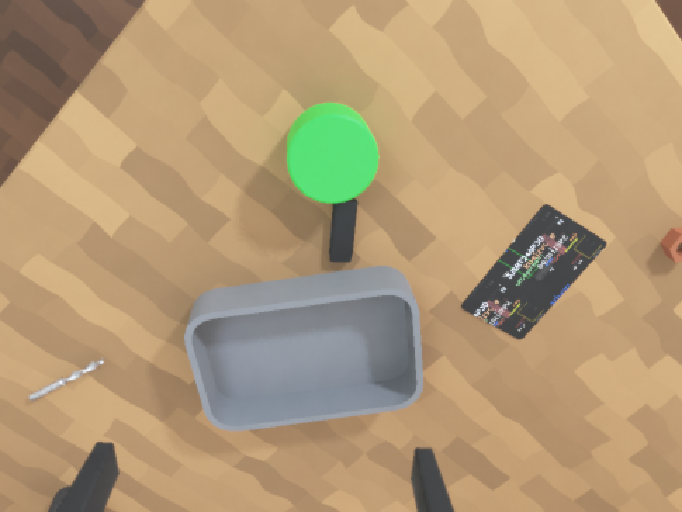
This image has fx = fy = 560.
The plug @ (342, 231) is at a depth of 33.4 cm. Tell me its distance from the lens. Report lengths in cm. 33.4 cm
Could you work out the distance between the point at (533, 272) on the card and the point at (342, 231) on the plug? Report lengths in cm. About 13 cm
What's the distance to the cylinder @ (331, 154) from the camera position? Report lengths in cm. About 28.7 cm
